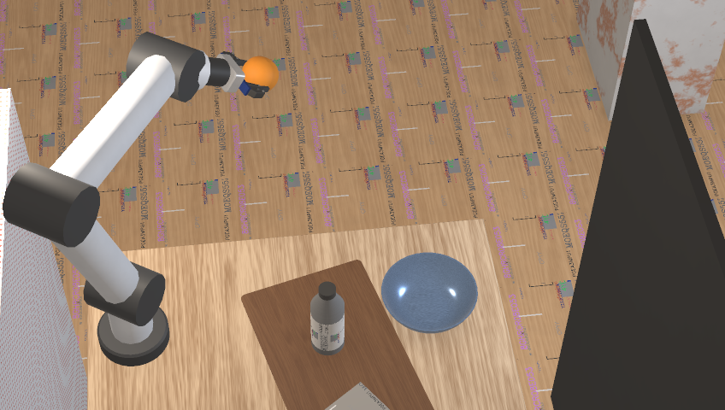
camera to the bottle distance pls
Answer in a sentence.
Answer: The camera is 2.39 m from the bottle.
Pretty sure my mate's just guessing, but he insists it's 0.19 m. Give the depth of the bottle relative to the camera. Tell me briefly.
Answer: Roughly 2.39 m.
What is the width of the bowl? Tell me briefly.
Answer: Roughly 0.17 m.
